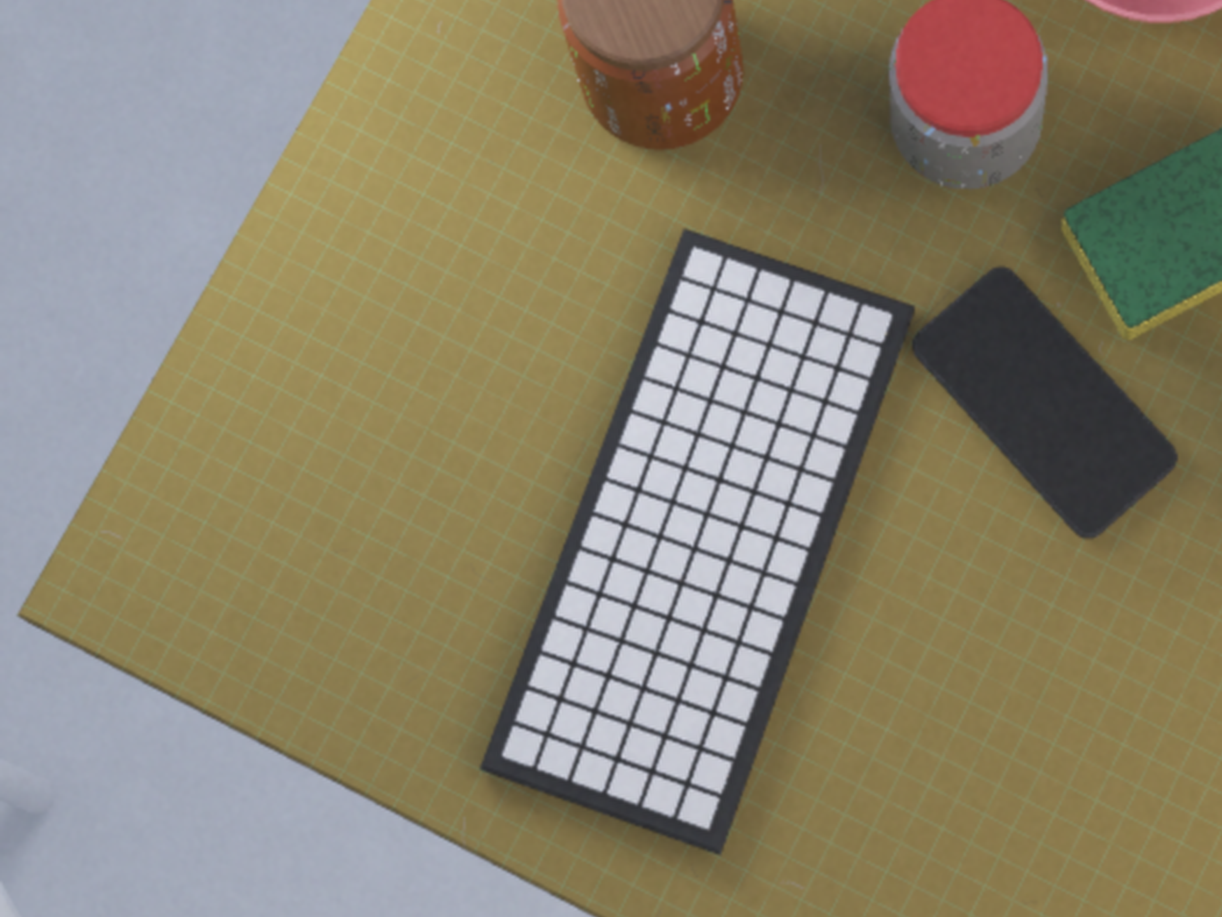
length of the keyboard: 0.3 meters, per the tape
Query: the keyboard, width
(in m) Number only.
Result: 0.13
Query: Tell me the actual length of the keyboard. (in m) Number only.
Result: 0.3
